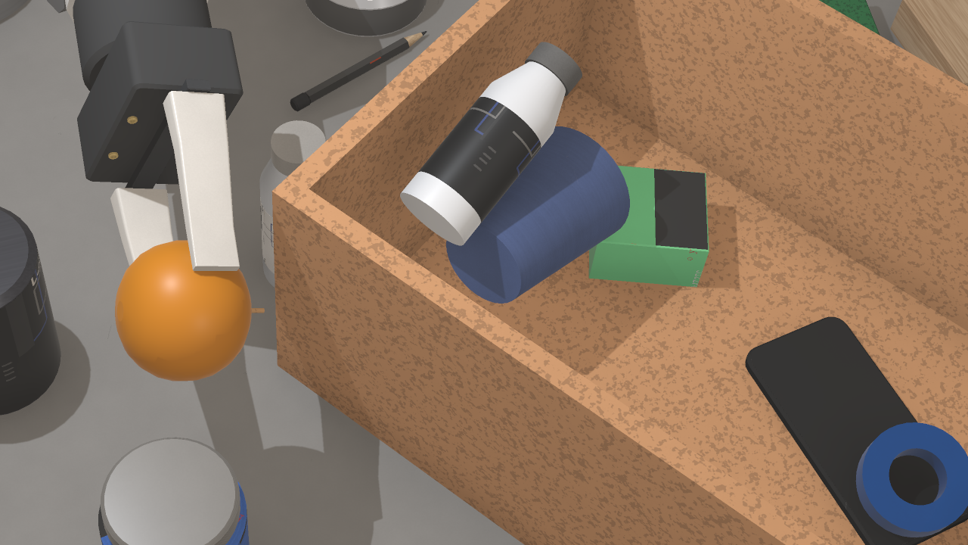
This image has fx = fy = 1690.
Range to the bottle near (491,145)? 90 centimetres
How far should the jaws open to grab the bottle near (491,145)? 4.3 centimetres
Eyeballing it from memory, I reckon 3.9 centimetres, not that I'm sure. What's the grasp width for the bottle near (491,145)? 4.3 centimetres
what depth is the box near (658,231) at 101.3 centimetres
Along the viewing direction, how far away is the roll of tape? 94.3 centimetres
